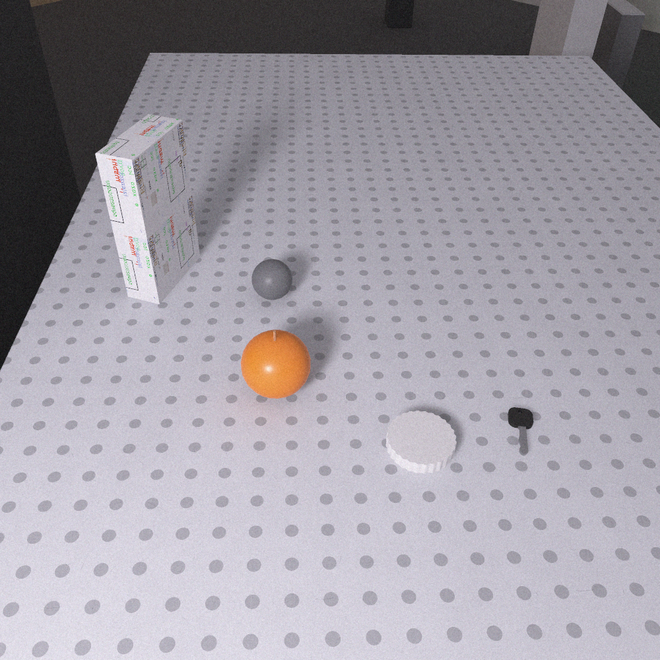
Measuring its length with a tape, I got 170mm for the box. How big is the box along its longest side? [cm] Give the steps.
Real span = 17.0 cm (given)
No estimate is needed, so the answer is 17.0 cm.
